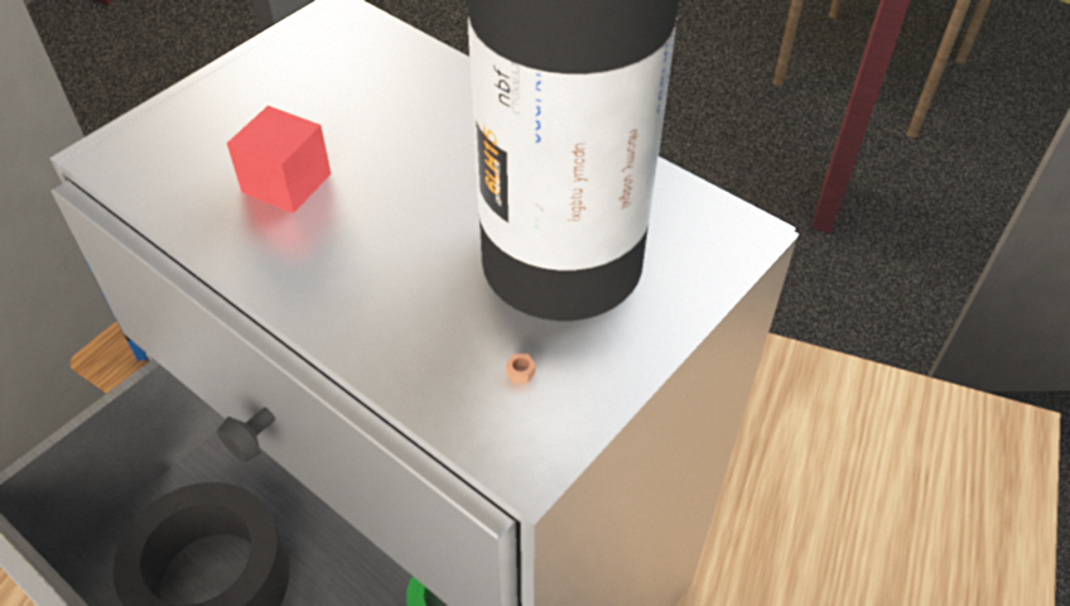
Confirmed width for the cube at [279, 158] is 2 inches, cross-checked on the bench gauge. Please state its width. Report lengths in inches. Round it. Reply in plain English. The cube at [279, 158] has a width of 2 inches.
